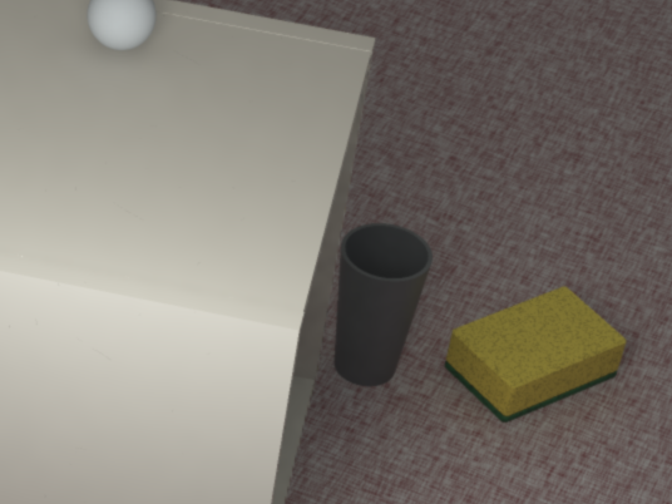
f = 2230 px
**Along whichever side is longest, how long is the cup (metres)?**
0.12

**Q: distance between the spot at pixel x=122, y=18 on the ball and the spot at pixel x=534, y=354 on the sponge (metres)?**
0.43

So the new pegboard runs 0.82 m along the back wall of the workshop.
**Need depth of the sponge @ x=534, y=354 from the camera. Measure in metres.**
1.61

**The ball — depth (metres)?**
1.36

